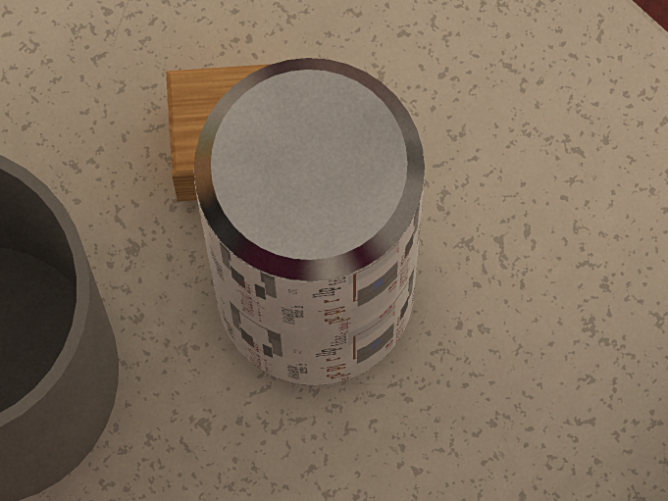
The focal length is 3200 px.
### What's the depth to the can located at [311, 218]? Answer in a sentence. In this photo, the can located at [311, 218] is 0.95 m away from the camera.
The depth of the can located at [311, 218] is 0.95 m.

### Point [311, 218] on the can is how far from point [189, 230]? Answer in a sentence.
Taking depth into account, point [311, 218] on the can and point [189, 230] are 0.185 m apart.

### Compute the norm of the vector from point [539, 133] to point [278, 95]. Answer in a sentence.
The Euclidean distance from point [539, 133] to point [278, 95] measures 0.199 m.

